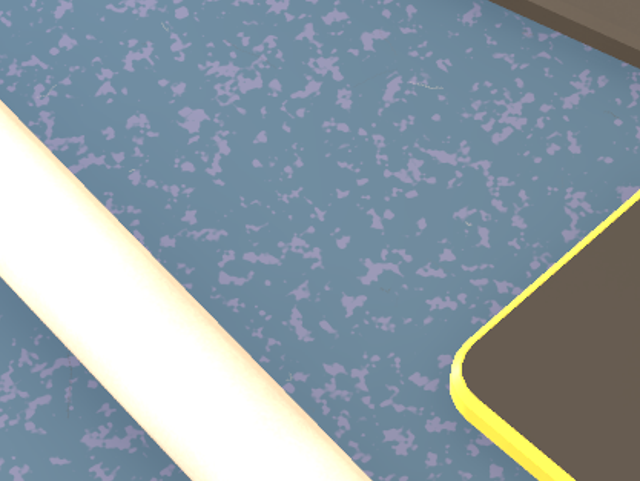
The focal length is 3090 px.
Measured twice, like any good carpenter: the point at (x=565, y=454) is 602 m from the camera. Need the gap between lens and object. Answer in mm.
602 m can't be right. It looks like about 602 millimetres.
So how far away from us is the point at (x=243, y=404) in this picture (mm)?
587 millimetres
